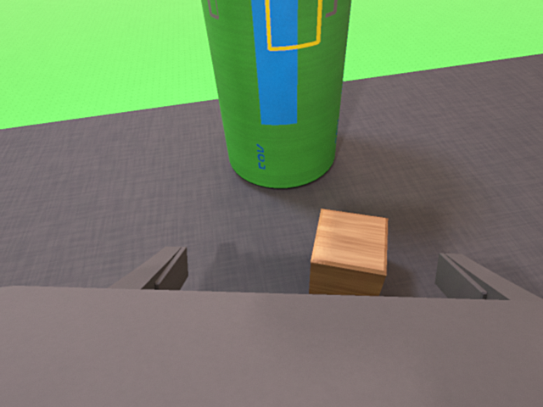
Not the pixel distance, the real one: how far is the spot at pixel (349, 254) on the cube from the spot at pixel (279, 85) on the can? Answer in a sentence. I get 3 in.
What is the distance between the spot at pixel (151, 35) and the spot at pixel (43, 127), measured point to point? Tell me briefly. About 89.3 in.
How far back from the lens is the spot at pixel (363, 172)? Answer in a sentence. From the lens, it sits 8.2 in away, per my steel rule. No need to estimate: it's 8.2 in.
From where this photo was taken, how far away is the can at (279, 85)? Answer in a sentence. It's 5.9 in away.
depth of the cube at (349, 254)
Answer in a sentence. The camera is 5.3 in from the cube at (349, 254).
